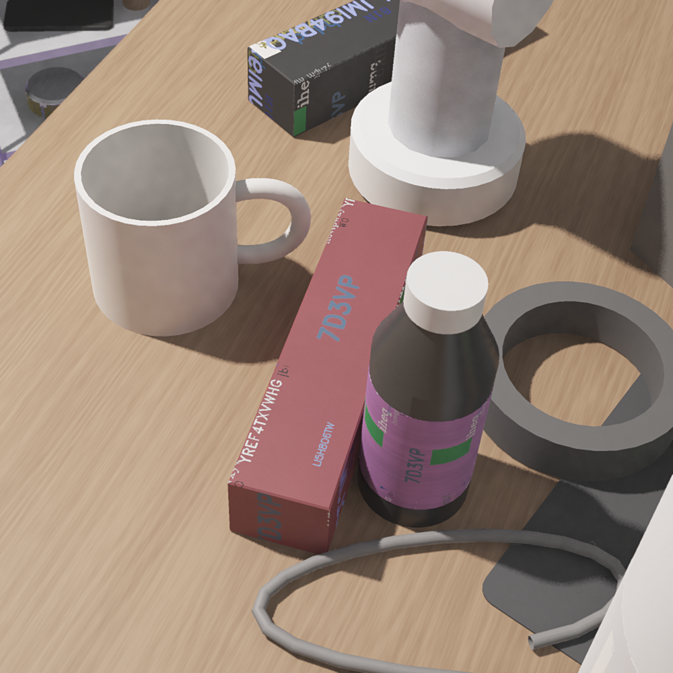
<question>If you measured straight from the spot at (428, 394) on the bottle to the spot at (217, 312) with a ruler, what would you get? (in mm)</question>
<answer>173 mm</answer>
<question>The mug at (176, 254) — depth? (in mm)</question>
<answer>529 mm</answer>
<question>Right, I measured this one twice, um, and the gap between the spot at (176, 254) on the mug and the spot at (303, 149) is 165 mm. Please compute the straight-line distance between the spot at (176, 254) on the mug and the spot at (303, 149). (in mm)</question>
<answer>165 mm</answer>
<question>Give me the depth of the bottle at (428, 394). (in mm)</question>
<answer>435 mm</answer>
